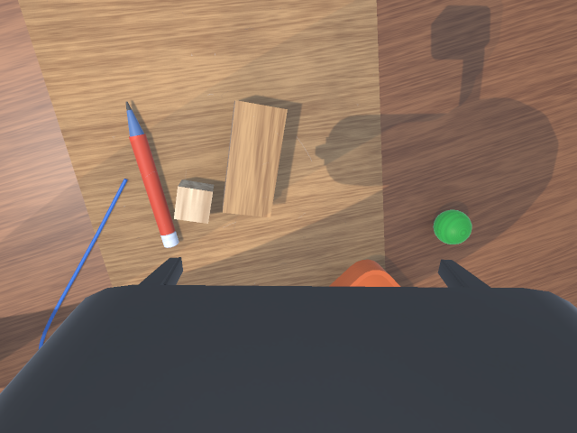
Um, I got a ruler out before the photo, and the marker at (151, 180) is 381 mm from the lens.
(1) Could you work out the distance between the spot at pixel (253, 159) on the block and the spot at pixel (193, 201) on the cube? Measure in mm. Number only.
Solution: 83
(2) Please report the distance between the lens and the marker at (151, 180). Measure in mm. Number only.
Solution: 381
